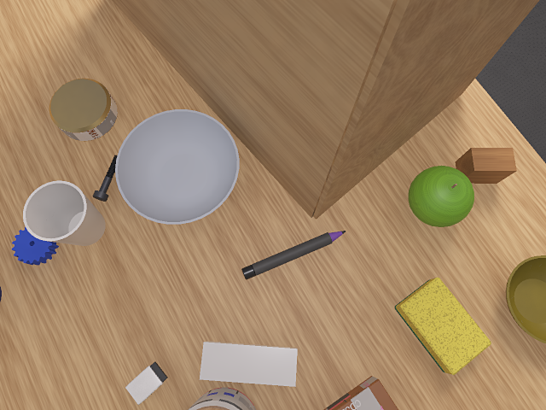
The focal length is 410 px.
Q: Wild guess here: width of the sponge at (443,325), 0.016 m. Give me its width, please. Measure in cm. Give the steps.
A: Distance from the camera ≈ 49.4 cm
Edges: (421, 343), (464, 308)
Size in the image = √((464 − 421)² + (343 − 308)²) = 55 px
True size = distance from the camera × size in the image ÷ focal length = 49.4 × 55 ÷ 410 = 6.6 cm
